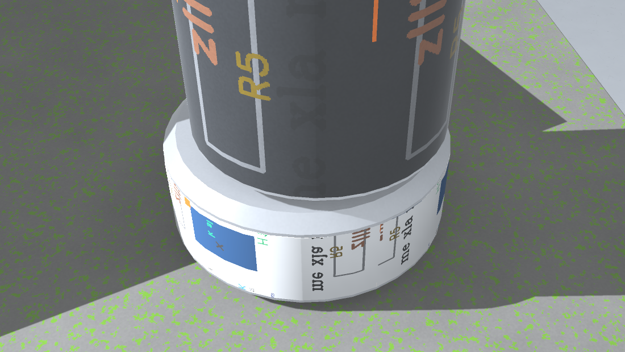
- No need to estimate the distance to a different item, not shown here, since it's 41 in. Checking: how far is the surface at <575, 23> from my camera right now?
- 84.5 in
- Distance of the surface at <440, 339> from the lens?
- 8.1 in
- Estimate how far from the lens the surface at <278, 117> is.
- 6.9 in
